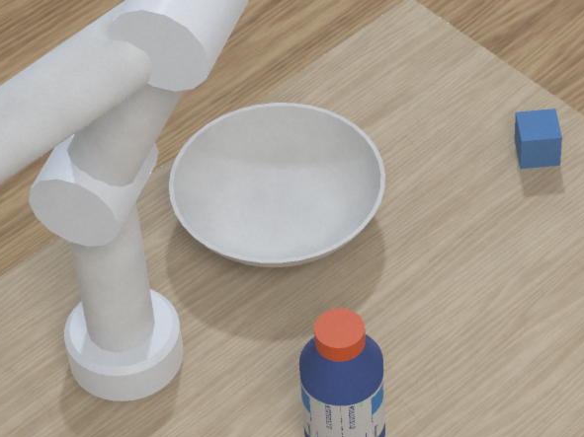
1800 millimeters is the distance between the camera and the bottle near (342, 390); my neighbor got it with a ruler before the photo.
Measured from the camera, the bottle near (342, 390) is 1800 millimeters away.
